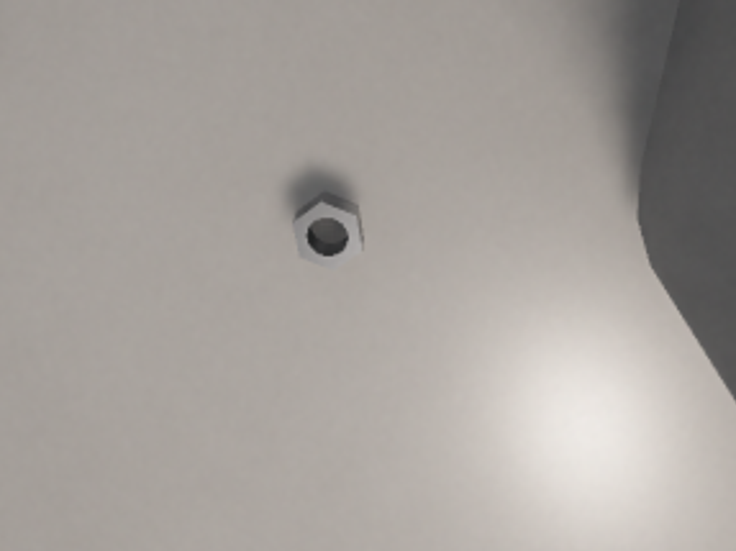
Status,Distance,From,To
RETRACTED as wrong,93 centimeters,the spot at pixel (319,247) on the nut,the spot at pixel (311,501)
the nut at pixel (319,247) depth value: 16 centimeters
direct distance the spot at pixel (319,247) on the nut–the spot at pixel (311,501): 7 centimeters
